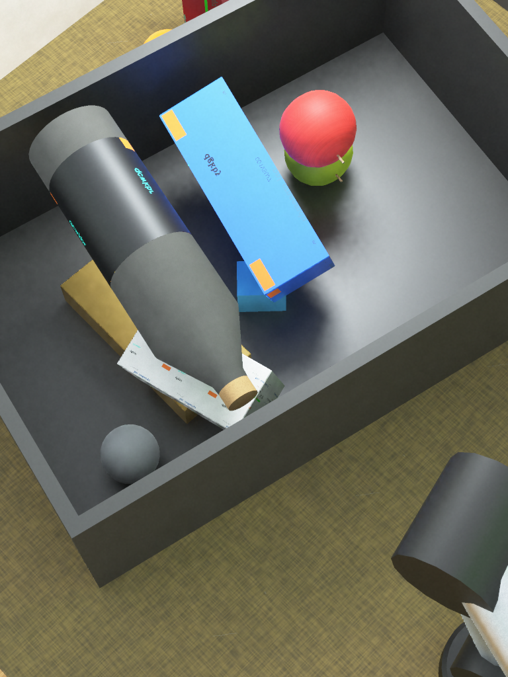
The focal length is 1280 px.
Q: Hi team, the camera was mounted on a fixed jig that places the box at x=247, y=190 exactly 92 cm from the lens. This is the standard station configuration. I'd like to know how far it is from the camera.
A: 92 cm.
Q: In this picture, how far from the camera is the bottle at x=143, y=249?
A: 83.8 cm.
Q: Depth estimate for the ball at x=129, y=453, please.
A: 89.2 cm.
